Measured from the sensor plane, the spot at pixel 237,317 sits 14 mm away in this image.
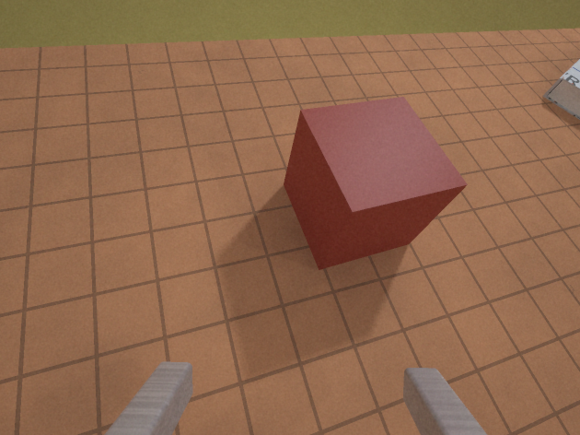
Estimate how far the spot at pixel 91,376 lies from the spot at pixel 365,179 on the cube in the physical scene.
roughly 12.3 centimetres
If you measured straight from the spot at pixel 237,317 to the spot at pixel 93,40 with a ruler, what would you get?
roughly 197.9 centimetres
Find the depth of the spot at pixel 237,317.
It looks closer to 14.2 centimetres, so I'd double-check that 14 mm.
